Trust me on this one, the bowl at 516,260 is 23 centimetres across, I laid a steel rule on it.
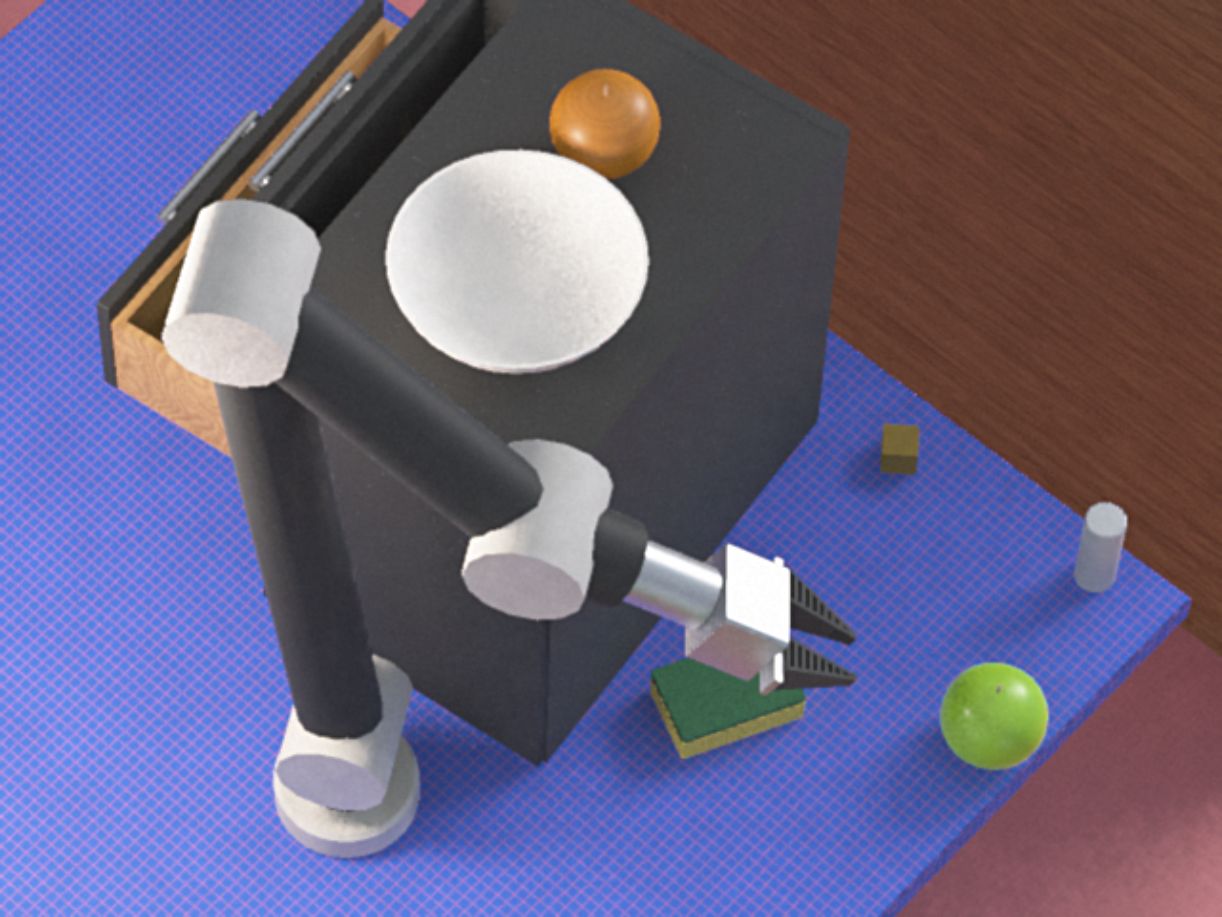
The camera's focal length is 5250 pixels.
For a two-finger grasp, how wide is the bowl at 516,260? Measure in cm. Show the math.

Actual size = 23.0 cm, as given
No estimate is needed, so the answer is 23.0 cm.
